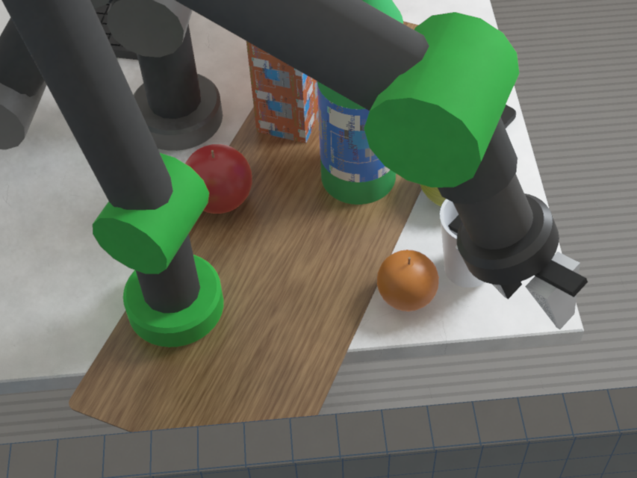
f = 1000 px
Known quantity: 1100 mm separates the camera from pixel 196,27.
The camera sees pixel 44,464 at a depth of 329 mm.
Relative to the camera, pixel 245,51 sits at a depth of 1075 mm.
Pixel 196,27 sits 1100 mm from the camera.
